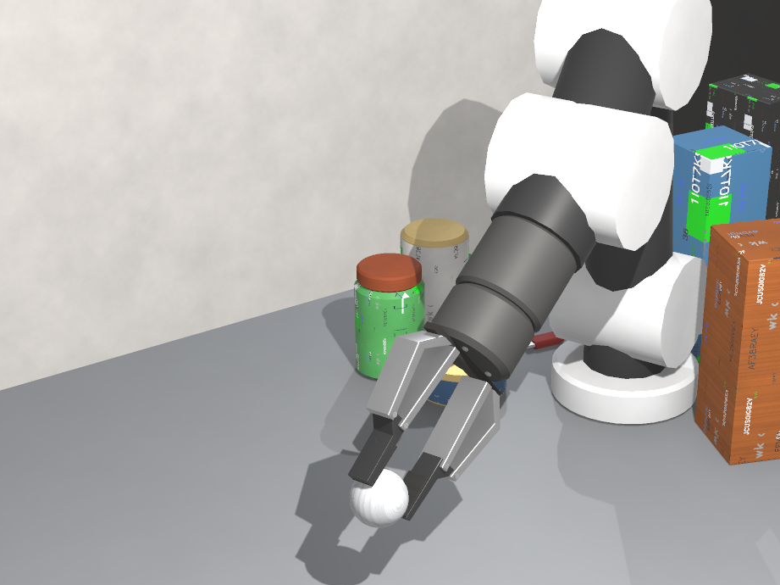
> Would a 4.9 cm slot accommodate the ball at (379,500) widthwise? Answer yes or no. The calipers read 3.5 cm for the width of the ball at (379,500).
yes
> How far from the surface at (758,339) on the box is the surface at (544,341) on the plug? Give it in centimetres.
25.1 cm
